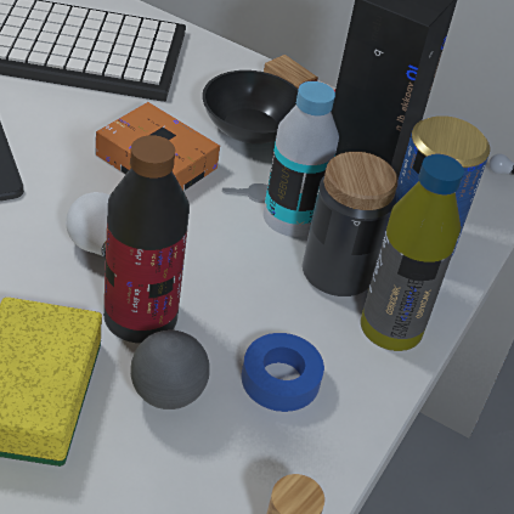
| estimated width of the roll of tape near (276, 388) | 6 cm |
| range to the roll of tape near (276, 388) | 74 cm |
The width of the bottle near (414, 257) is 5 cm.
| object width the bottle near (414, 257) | 5 cm |
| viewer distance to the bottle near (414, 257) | 72 cm |
